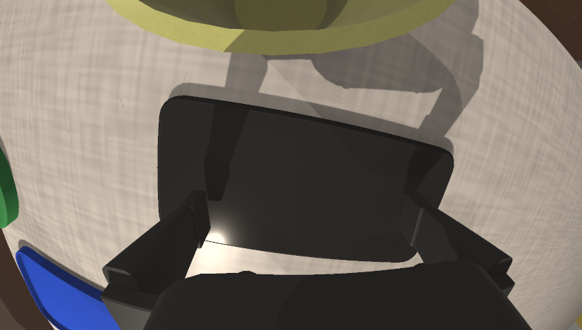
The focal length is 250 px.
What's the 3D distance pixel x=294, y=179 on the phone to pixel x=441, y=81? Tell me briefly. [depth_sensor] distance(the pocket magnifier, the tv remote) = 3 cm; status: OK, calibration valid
Around 10 cm.
